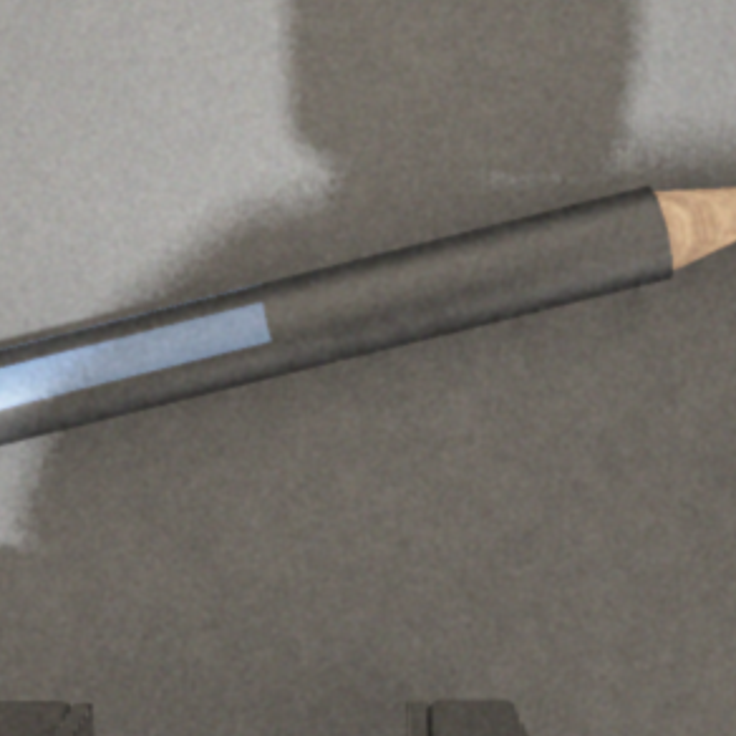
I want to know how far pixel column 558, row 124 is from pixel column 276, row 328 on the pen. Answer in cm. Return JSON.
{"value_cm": 4}
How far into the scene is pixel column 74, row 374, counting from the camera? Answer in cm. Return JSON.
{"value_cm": 12.1}
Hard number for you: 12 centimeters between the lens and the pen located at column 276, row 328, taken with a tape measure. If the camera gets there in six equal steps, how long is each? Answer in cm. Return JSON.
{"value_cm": 2}
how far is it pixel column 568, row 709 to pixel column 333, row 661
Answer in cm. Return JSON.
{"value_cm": 3}
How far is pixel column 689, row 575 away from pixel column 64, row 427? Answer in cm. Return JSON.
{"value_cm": 7.7}
